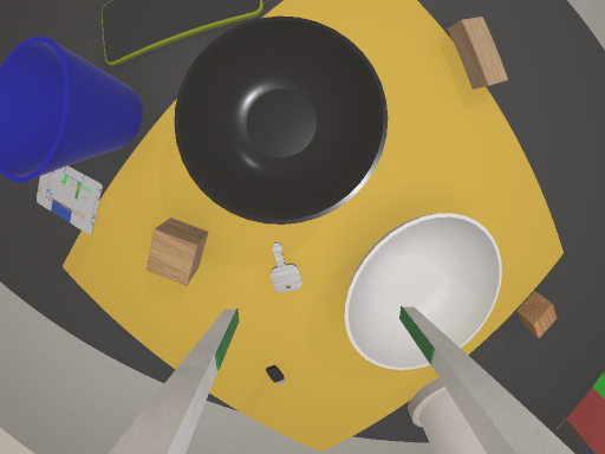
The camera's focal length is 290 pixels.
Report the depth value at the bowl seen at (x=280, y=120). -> The distance between the lens and the bowl seen at (x=280, y=120) is 21.5 cm.
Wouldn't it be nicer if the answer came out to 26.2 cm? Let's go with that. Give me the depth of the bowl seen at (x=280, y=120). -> Measured from the camera, the bowl seen at (x=280, y=120) is 21.5 cm away.
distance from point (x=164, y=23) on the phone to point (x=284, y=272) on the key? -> Straight-line distance, point (x=164, y=23) on the phone to point (x=284, y=272) on the key: 23.9 cm.
